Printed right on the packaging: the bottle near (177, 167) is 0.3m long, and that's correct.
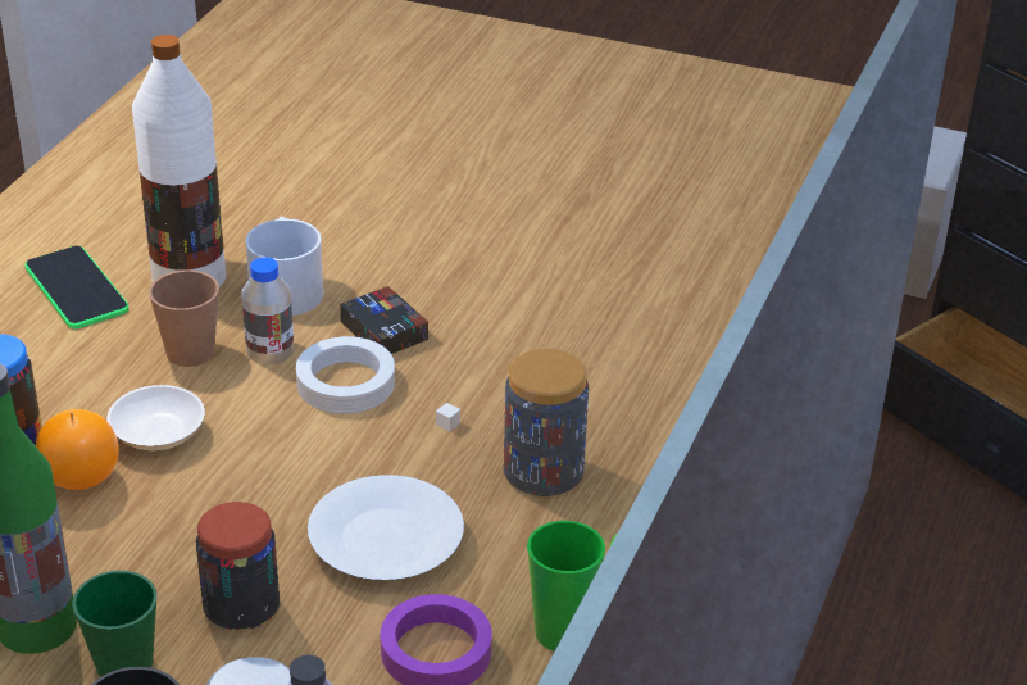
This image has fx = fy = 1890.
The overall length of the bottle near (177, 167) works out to 0.3m.
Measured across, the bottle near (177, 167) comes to 0.1m.
